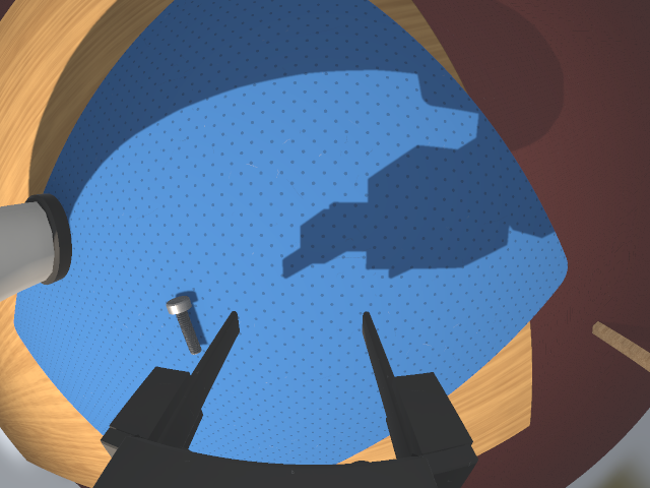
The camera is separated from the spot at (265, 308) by 18.8 cm.
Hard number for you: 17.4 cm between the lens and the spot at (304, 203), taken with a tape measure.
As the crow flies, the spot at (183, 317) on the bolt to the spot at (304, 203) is 12 cm.
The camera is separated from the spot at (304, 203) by 17.4 cm.
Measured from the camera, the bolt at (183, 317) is 17.7 cm away.
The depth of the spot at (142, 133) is 16.3 cm.
